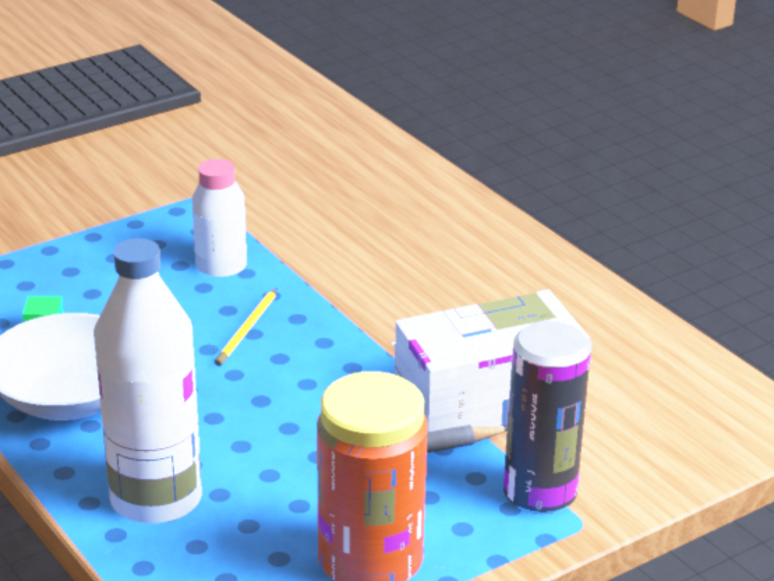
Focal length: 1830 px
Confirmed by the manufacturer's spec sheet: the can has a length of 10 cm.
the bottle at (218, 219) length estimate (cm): 7.1
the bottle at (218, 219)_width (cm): 3.1
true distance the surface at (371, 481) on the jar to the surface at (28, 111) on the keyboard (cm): 54.2
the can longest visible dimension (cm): 10
